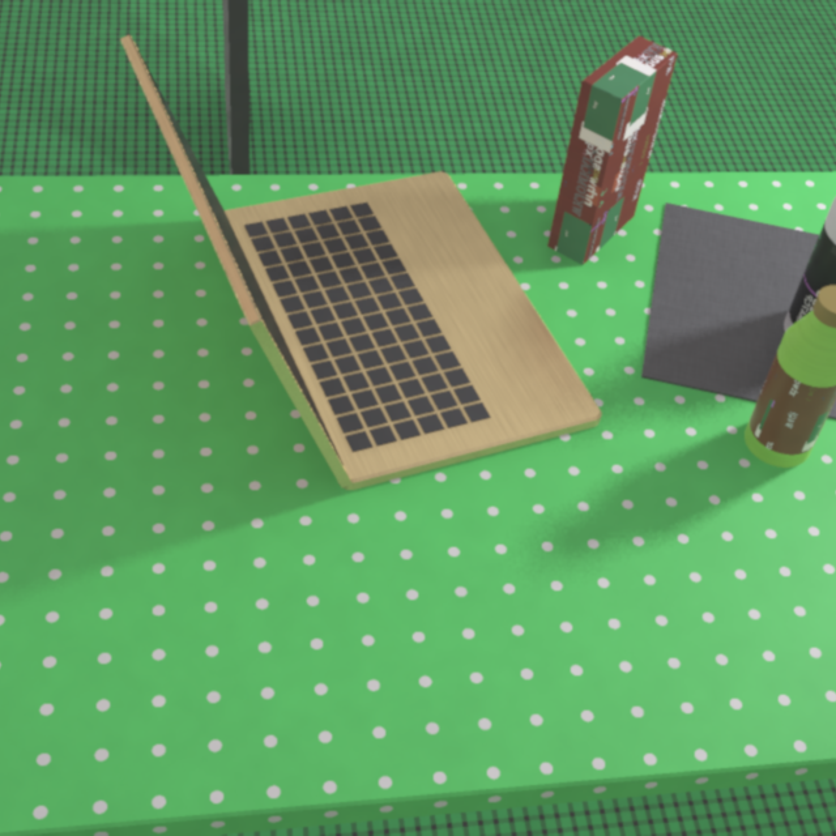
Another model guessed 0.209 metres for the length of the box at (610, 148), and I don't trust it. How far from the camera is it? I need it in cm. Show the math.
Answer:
True size: about 19.1 cm
Opposite edges: (577, 262), (637, 37)
Size in the image = sqrt((637 - 577)^2 + (262 - 37)^2) = 233 px
Focal length: about 1330 px
Depth = focal length * true size / size in the image = 1330 * 19.1 / 233 = 109.0 cm
